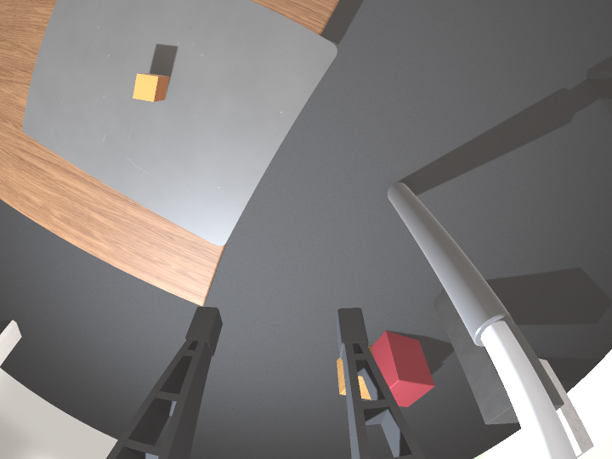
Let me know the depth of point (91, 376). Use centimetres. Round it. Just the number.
188

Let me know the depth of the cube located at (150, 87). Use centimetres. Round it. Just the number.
27

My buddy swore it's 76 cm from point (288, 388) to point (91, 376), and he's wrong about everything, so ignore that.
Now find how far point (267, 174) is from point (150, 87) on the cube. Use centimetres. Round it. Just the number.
82

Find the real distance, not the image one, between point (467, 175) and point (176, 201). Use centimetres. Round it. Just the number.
112

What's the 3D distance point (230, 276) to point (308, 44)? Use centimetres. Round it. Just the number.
117

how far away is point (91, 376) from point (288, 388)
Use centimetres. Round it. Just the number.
181

